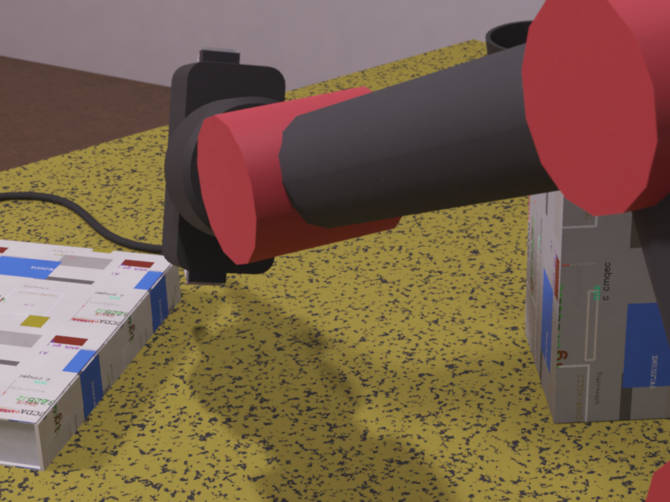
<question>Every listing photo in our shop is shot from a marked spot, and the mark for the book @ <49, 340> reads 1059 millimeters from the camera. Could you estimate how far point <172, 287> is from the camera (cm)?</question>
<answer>The camera is 117.2 cm from point <172, 287>.</answer>
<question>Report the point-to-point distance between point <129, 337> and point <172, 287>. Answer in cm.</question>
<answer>It comes to 8.8 cm.</answer>
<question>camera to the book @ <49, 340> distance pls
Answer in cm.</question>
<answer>That's 105.9 cm.</answer>
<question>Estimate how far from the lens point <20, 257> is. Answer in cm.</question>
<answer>The camera is 118.4 cm from point <20, 257>.</answer>
